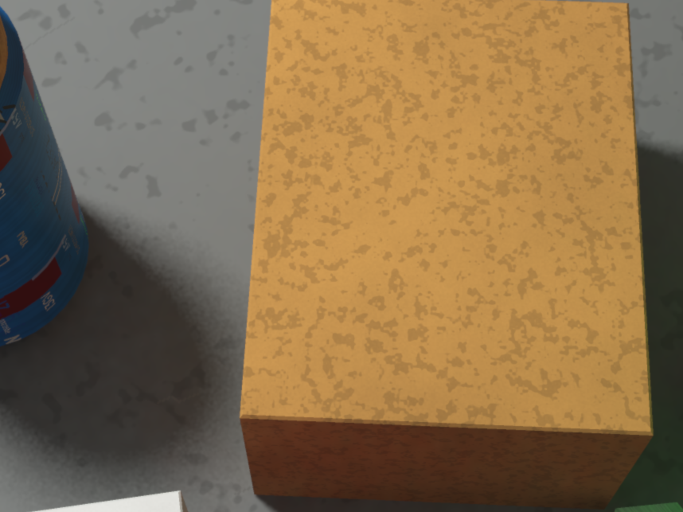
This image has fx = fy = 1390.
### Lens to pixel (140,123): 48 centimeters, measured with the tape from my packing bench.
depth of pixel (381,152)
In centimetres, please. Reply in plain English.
Along the camera's viewing axis, pixel (381,152) is 39.1 centimeters out.

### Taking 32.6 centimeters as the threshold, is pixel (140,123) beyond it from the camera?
yep

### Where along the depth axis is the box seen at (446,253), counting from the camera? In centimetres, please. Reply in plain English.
The box seen at (446,253) is at a depth of 37.8 centimeters.

